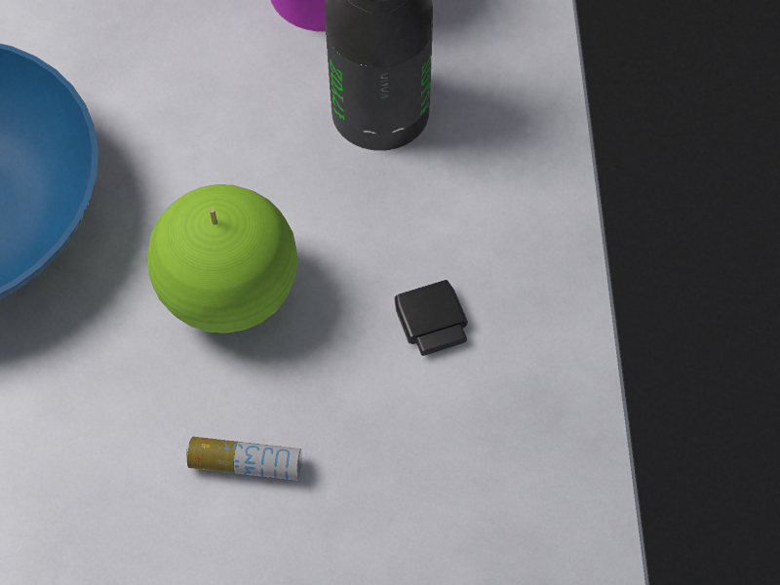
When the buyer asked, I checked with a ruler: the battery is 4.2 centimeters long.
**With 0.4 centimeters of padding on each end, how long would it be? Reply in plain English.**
That would be 5 centimeters.

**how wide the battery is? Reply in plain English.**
1.1 centimeters

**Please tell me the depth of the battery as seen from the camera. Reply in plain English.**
The depth is 48.9 centimeters.

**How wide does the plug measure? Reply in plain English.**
2.4 centimeters wide.

